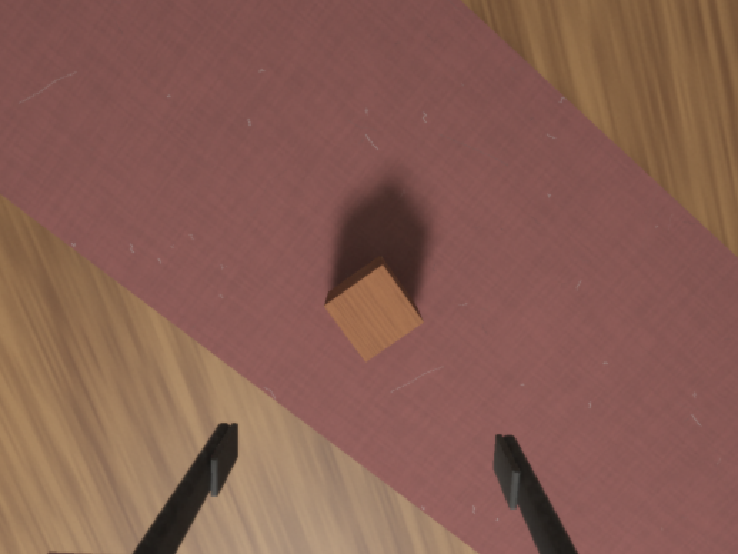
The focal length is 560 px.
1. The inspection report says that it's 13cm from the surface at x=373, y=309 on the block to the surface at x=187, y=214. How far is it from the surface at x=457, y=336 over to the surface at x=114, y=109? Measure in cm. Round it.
25
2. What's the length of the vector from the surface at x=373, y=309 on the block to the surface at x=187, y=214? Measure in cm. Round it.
13
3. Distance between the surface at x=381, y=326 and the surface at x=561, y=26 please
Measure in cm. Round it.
21
